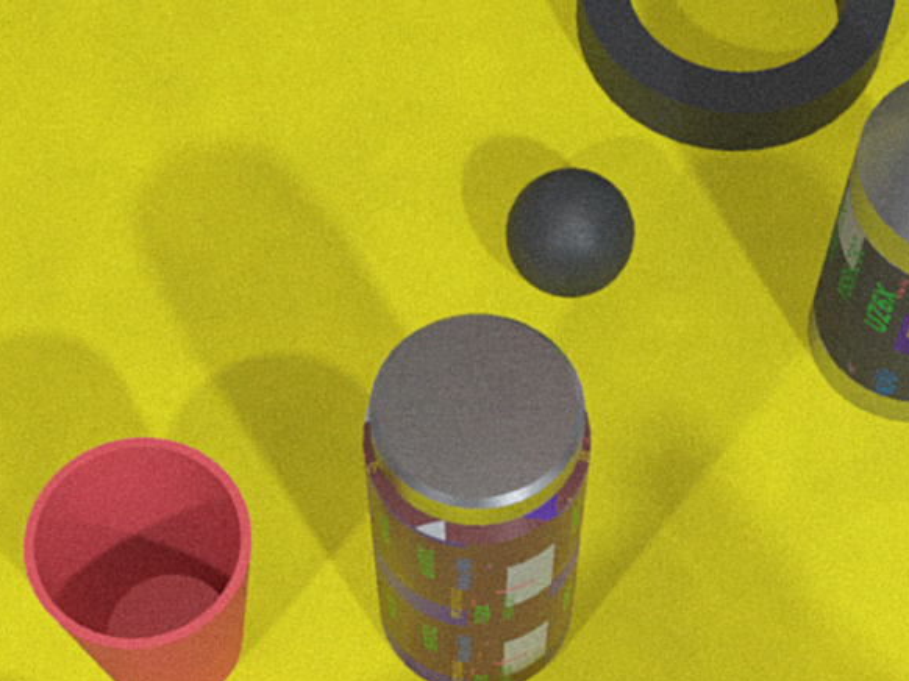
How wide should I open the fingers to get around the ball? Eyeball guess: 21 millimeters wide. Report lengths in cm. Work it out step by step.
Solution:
Depth ≈ 75.2 cm
Edges: (506, 232), (634, 232)
Span in the image = 634 - 506 = 128 px
Focal length ≈ 2310 px
Real span = depth * span in the image / focal length = 75.2 * 128 / 2310 = 4.2 cm
